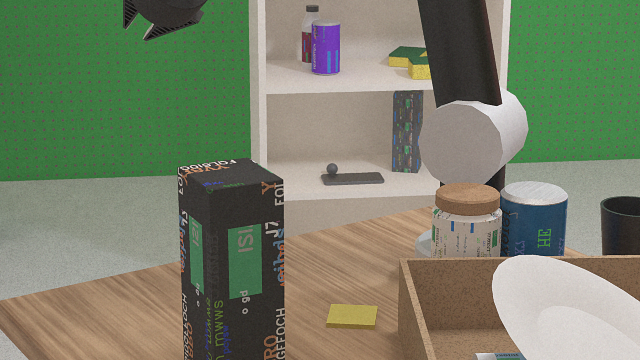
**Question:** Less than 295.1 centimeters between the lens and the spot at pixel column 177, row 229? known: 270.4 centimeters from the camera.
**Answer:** Yep.

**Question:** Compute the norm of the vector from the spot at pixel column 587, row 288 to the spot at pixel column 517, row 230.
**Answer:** 12.2 centimeters.

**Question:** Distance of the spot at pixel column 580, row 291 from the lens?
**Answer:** 83.5 centimeters.

